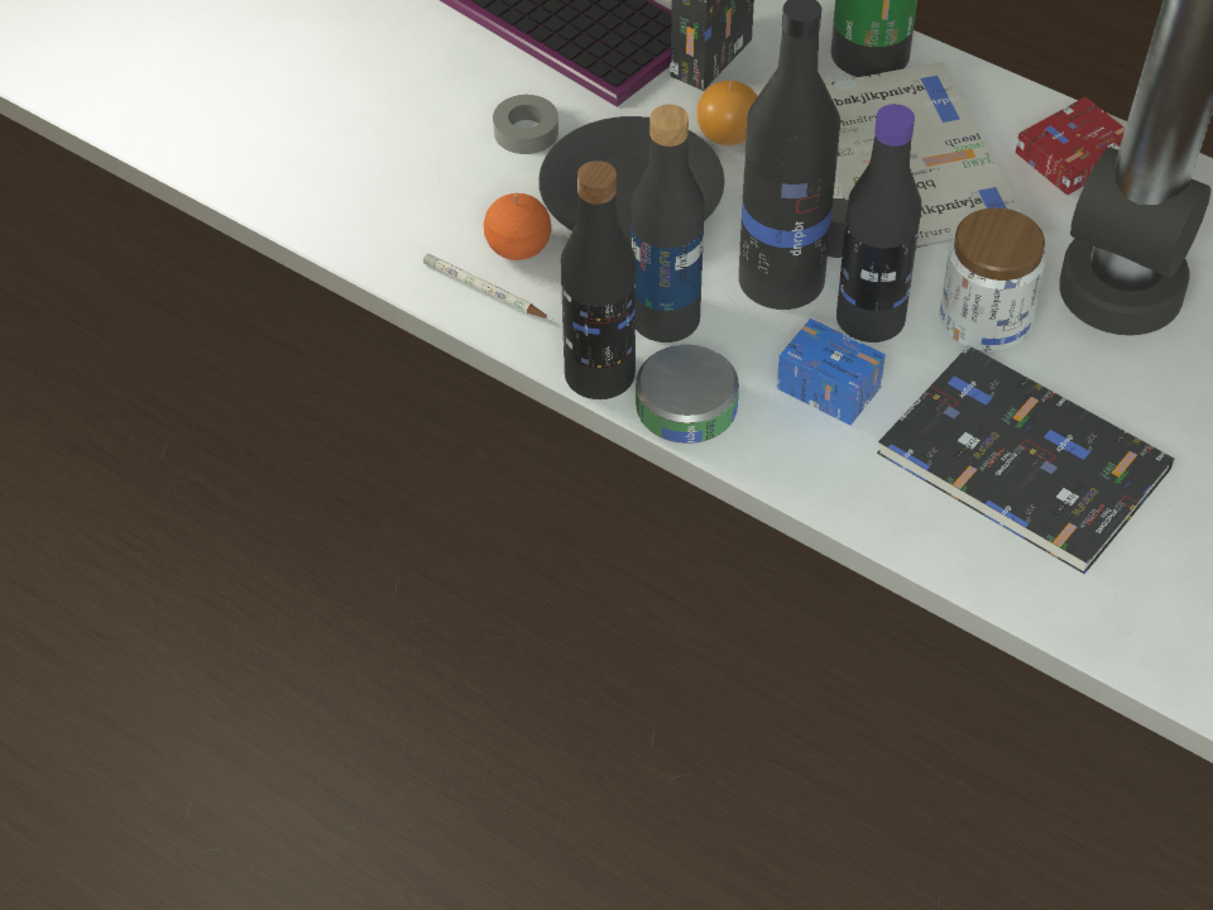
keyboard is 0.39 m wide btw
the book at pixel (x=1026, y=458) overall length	0.2 m
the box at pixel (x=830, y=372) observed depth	1.84 m
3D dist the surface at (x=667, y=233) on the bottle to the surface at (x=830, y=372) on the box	0.18 m
